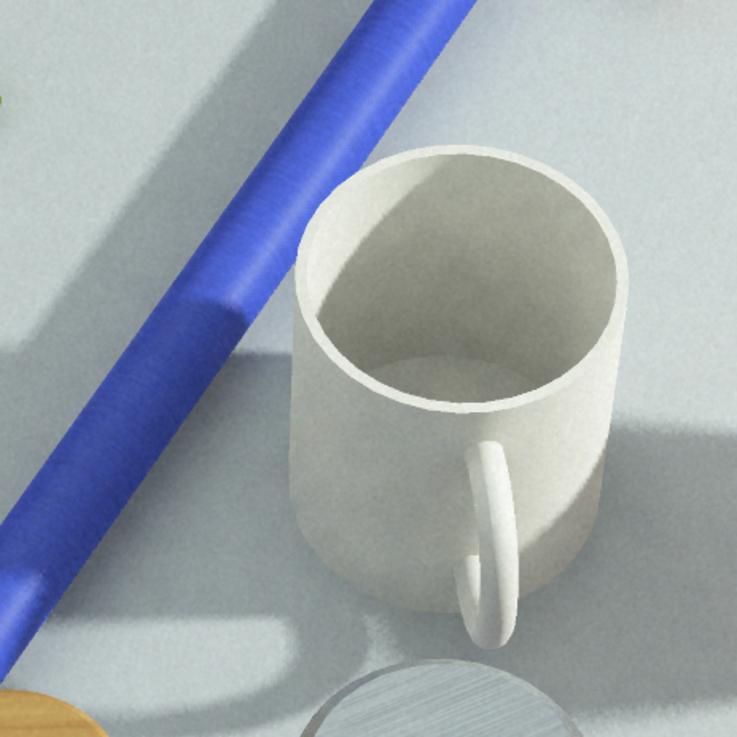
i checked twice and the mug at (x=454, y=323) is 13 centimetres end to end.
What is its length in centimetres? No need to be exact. 13
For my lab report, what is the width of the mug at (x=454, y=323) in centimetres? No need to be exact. 9
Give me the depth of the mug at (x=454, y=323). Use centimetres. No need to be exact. 125
